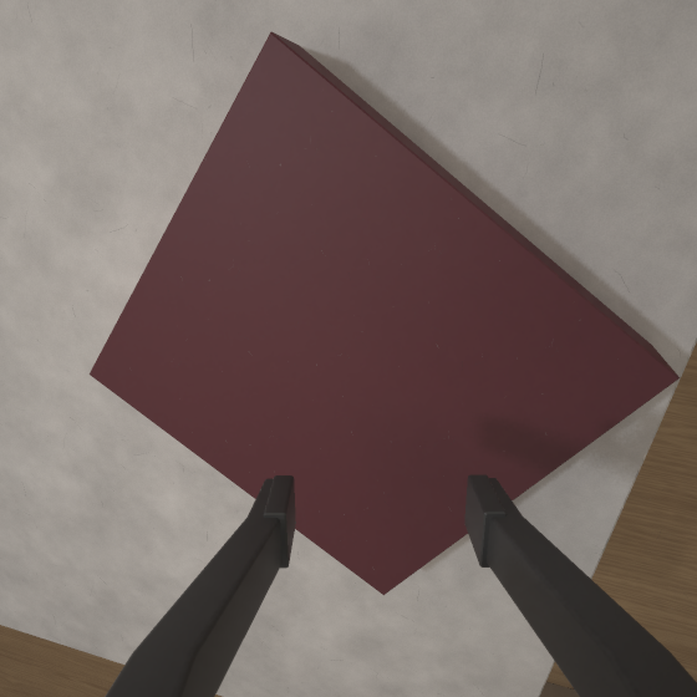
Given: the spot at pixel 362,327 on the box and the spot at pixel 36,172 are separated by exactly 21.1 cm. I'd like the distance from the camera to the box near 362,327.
23 cm.
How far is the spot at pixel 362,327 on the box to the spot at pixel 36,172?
21.1 cm.
